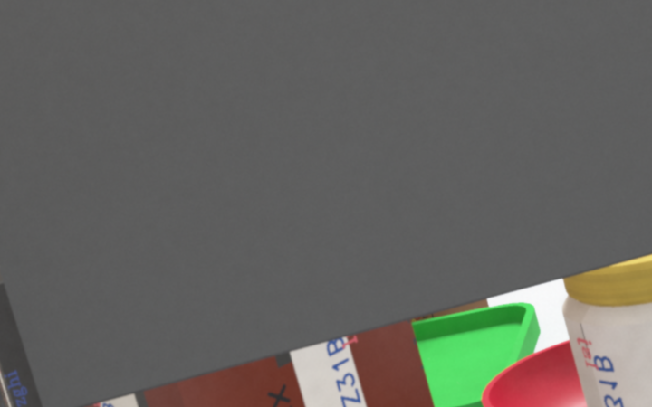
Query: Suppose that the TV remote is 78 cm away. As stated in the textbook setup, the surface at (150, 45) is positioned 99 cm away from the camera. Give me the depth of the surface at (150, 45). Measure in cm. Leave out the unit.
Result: 99
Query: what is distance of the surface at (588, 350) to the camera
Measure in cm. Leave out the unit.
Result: 120
